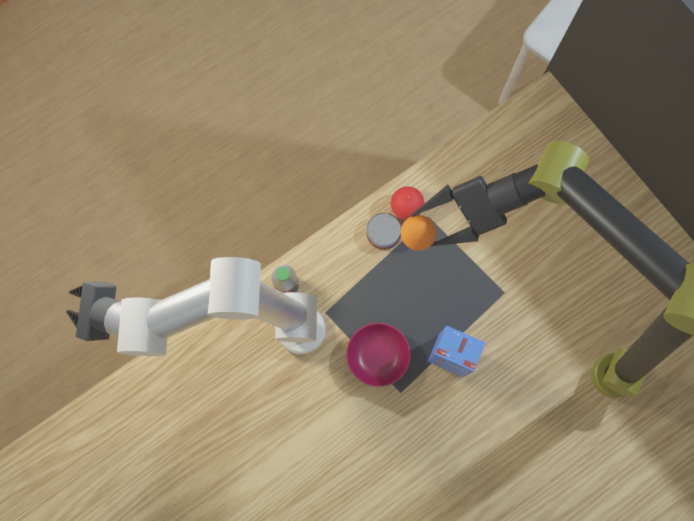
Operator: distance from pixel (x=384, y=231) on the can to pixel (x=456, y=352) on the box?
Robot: Around 1 ft
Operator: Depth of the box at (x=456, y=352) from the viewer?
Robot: Around 5 ft
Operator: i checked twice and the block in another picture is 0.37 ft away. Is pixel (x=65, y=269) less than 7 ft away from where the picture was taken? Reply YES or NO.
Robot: NO
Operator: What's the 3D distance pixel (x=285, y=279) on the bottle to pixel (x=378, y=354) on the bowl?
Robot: Around 1 ft
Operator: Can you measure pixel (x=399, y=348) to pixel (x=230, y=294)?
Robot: Around 2 ft
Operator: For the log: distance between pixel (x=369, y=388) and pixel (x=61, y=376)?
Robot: Around 4 ft
